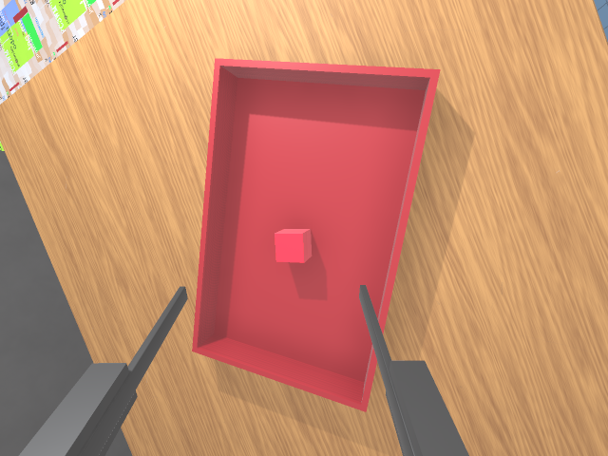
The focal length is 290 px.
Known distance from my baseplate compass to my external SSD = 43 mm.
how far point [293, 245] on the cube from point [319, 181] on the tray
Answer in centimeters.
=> 6.9 cm
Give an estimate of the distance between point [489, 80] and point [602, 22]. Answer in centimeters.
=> 49.8 cm
